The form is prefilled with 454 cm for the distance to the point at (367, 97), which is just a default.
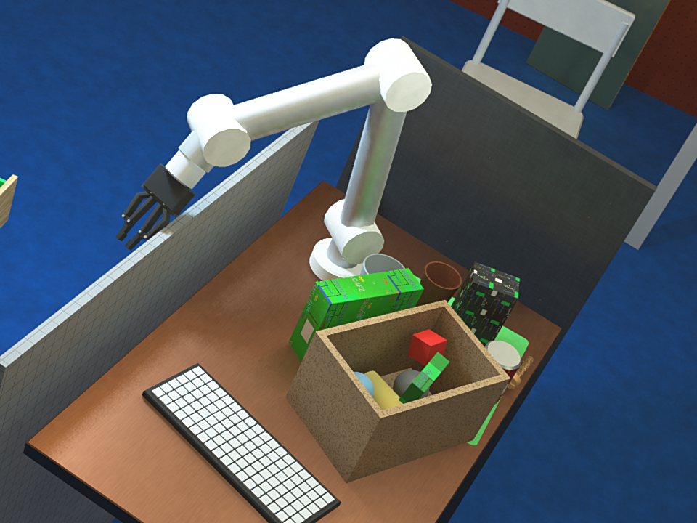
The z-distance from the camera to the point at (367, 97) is 234 cm.
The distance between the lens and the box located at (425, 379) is 231 cm.
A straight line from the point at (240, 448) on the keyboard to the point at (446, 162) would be 96 cm long.
